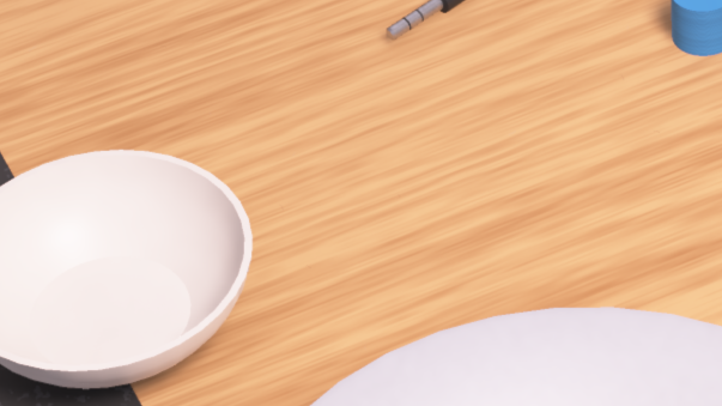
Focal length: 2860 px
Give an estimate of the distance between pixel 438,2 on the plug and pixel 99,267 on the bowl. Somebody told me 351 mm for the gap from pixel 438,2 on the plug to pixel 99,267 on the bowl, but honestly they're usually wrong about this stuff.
204 mm
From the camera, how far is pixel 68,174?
1162 mm
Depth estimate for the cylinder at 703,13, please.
1210 mm
